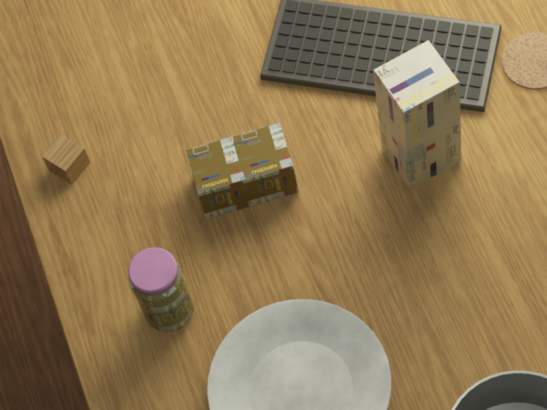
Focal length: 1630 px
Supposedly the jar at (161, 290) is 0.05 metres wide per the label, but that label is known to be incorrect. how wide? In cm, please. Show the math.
Distance from the camera ≈ 194.8 cm
Opposite edges: (137, 300), (184, 279)
Apparent span = √((184 - 137)² + (300 - 279)²) = 51 px
Real span = distance from the camera × apparent span / focal length = 194.8 × 51 / 1630 = 6.1 cm
